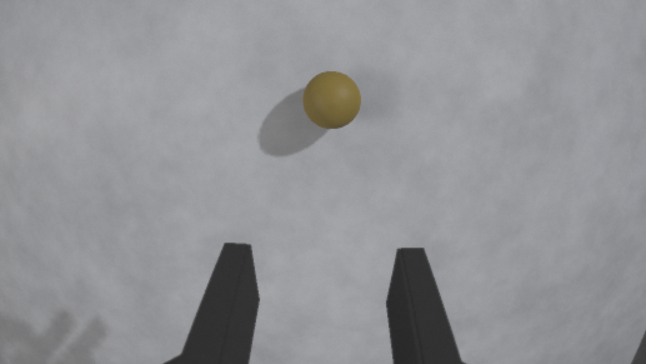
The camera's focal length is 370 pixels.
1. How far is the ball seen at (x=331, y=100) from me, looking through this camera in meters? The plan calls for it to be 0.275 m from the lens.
The camera is 0.243 m from the ball seen at (x=331, y=100).
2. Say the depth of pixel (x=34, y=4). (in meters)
About 0.244 m from the camera.
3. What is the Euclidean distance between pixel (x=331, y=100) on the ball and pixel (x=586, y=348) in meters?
Looks like 0.507 m.
